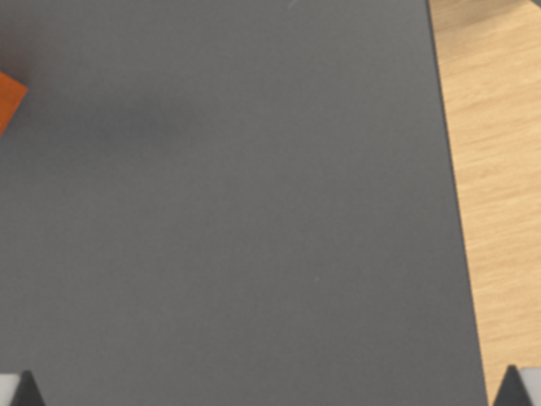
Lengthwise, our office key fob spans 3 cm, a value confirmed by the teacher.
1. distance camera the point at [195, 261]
About 28 cm
